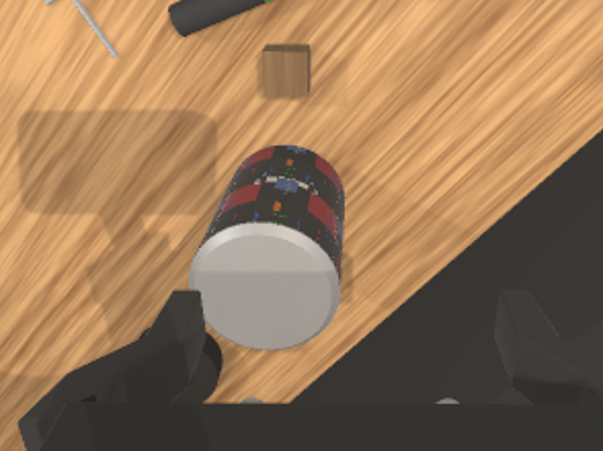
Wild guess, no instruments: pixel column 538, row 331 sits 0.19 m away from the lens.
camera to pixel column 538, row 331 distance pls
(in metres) 0.136 m
